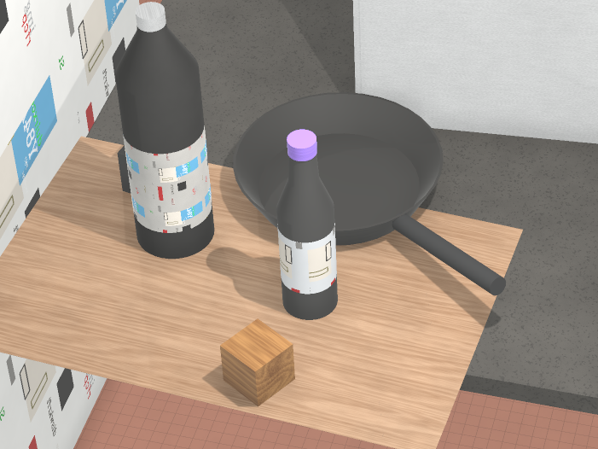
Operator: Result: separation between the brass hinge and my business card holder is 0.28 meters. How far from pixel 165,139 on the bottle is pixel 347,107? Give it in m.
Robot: 0.32
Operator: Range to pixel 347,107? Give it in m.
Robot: 2.31
